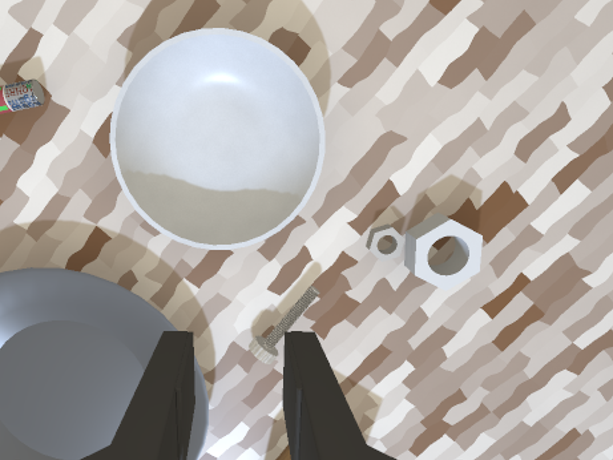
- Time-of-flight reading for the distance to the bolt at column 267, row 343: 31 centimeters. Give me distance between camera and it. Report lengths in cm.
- 31 centimeters.
